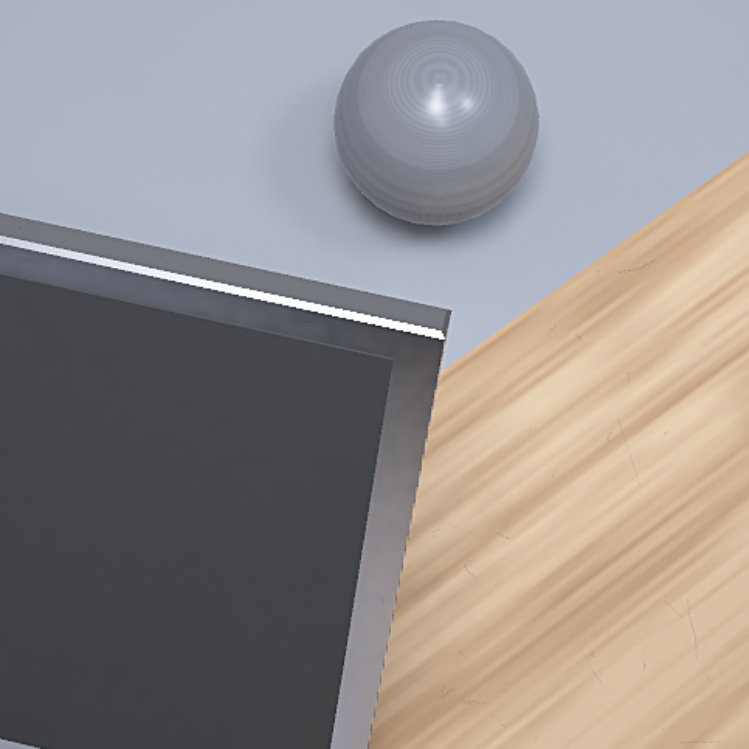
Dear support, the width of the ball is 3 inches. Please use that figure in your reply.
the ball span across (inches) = 3
